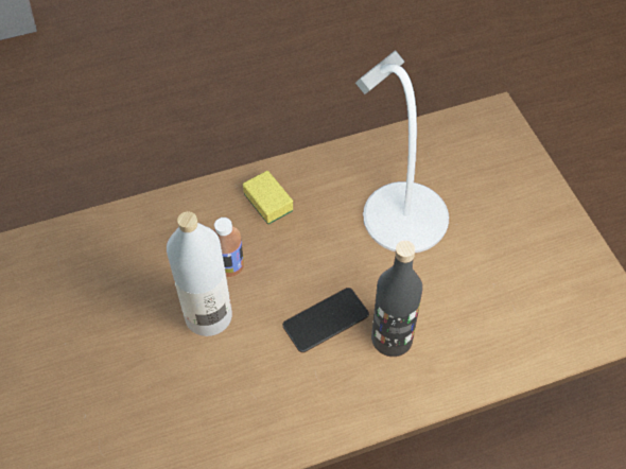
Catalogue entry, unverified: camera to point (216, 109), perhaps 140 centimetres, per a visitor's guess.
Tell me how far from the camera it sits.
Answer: About 281 centimetres.
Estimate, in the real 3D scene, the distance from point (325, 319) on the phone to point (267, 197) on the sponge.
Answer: About 28 centimetres.
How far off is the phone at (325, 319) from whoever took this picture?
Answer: About 160 centimetres.
